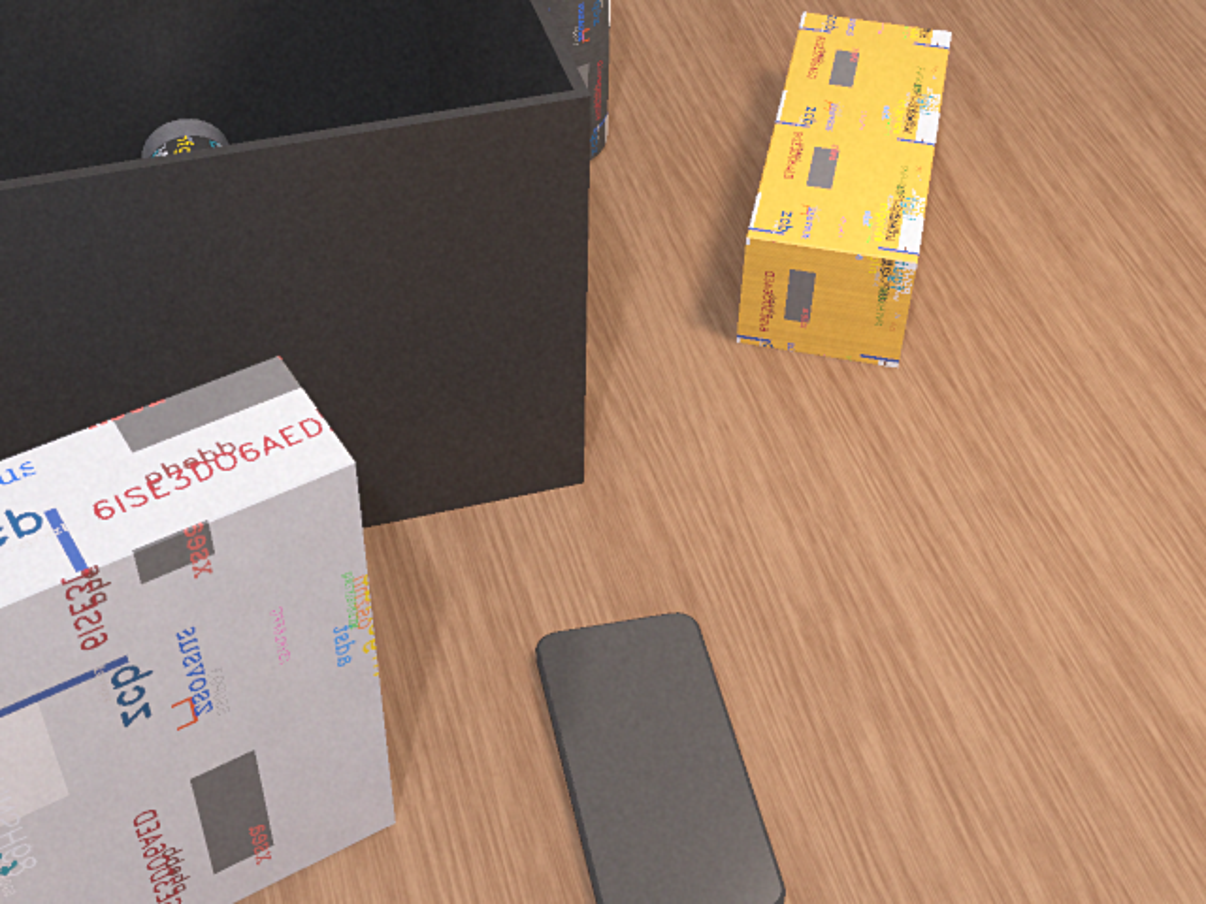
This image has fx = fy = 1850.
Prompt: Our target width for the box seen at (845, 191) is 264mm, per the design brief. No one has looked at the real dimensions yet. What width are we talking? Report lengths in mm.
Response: Approx. 81 millimetres

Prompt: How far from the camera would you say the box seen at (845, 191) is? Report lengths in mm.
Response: Approx. 917 millimetres

